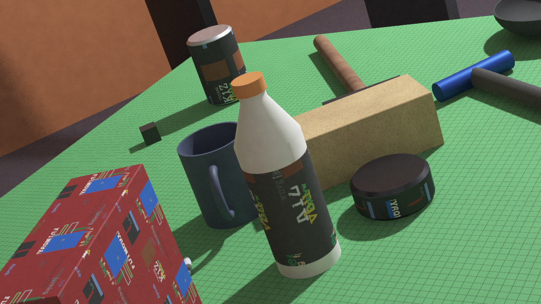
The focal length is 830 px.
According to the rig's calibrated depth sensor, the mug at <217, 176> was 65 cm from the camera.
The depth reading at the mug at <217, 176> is 65 cm.
